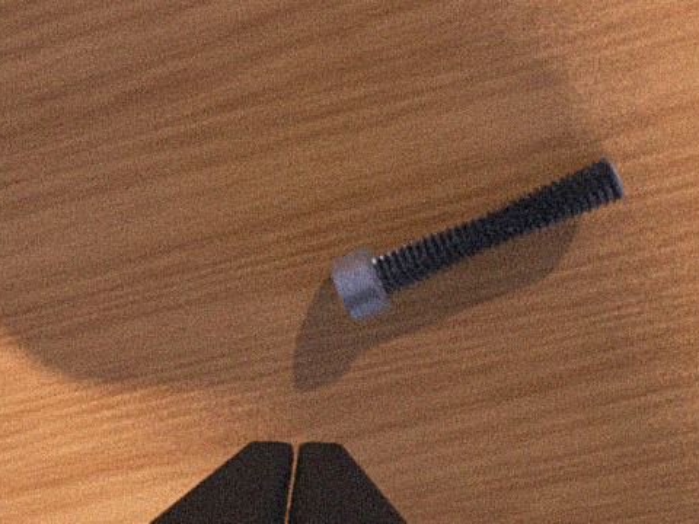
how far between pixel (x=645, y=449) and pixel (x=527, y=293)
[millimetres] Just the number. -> 52
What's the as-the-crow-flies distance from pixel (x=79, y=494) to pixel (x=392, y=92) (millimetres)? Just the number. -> 119
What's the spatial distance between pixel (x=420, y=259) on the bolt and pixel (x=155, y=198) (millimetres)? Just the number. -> 49
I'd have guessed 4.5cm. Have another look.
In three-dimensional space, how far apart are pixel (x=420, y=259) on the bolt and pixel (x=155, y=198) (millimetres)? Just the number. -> 49
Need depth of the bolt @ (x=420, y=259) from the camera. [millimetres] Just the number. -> 108
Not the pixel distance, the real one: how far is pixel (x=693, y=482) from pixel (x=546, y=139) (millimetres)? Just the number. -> 94
